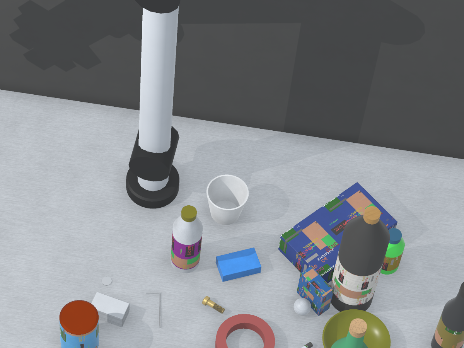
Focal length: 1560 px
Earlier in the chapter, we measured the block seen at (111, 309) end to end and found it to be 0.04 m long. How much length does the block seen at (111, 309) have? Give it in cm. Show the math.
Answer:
True size ≈ 4.0 cm (your figure)
Answer: 4.0 cm
